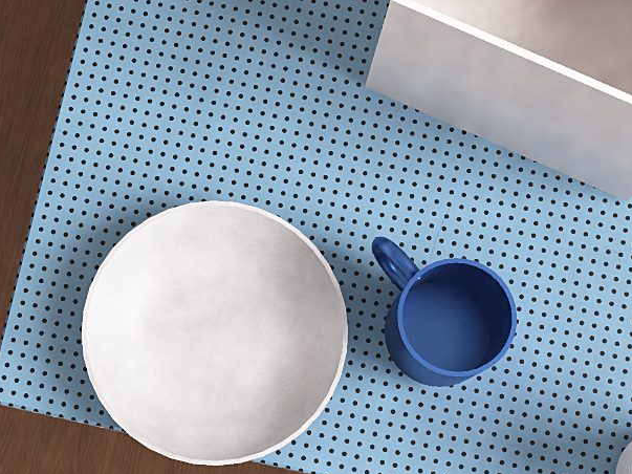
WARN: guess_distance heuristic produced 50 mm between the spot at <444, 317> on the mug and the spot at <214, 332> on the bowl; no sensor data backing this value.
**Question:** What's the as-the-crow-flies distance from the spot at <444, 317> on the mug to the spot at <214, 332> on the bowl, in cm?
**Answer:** It's about 15.9 centimeters.

